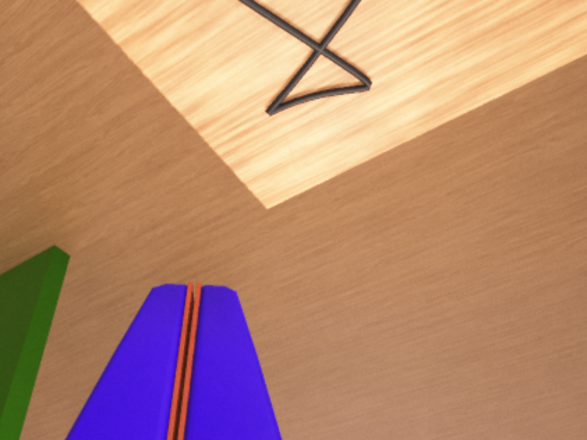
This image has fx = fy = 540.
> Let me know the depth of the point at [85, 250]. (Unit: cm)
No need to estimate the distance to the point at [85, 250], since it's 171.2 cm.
171.2
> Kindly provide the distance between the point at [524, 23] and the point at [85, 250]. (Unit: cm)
160.4
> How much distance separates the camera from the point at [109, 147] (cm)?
143.2
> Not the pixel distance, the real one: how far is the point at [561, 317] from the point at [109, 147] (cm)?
180.3
